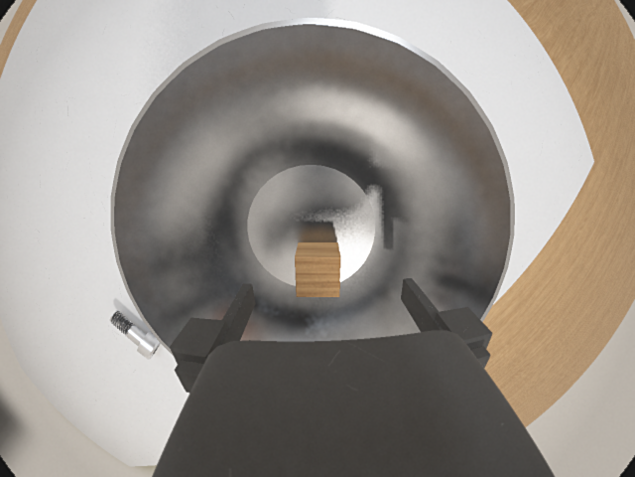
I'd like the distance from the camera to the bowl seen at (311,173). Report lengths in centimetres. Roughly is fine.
Roughly 13 centimetres.
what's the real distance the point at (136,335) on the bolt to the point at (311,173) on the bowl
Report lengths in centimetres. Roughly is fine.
Roughly 21 centimetres.
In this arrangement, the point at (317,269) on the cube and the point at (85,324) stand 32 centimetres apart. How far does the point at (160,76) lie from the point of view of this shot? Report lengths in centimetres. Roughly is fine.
Roughly 12 centimetres.
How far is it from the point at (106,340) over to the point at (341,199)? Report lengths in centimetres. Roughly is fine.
Roughly 32 centimetres.
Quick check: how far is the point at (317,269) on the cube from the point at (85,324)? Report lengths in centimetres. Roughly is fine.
32 centimetres.
